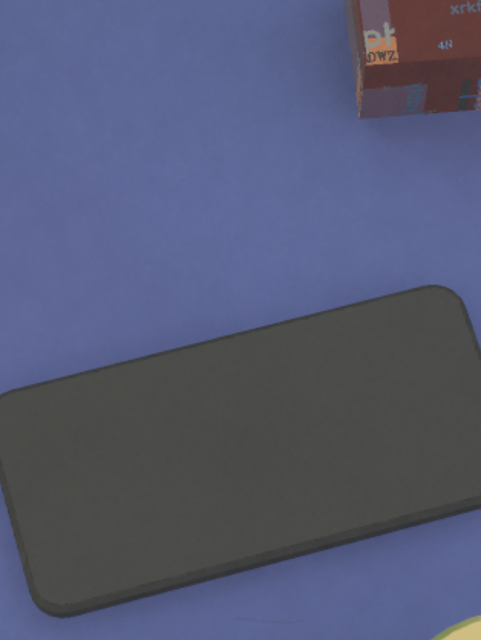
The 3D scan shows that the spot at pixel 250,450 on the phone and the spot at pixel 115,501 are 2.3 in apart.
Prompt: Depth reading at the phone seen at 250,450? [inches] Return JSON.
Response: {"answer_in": 44.4}

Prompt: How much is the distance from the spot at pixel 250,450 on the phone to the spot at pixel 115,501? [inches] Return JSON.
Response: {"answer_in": 2.3}

